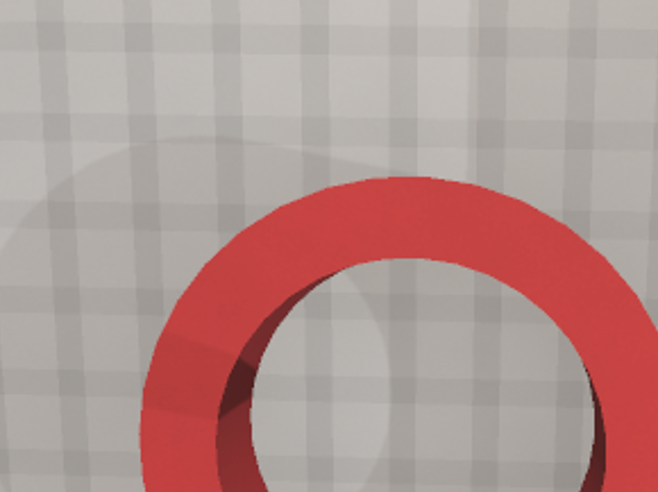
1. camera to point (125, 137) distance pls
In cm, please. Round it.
20
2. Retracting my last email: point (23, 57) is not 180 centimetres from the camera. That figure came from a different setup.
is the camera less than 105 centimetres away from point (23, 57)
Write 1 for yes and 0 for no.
1
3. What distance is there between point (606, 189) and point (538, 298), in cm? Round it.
4
